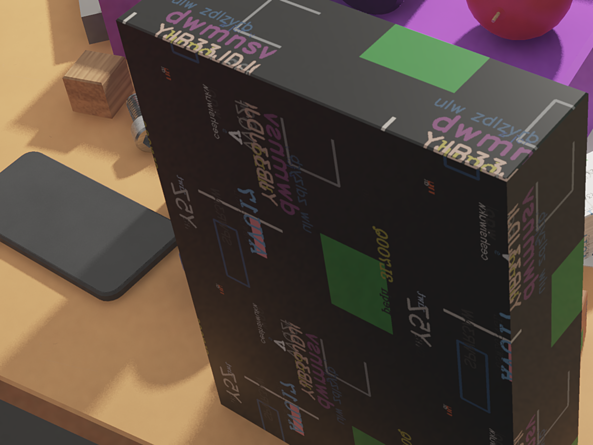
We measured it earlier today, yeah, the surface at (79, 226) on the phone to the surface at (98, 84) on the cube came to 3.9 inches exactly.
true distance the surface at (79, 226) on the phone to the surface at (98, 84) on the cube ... 3.9 inches
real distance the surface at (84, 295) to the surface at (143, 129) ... 4.4 inches
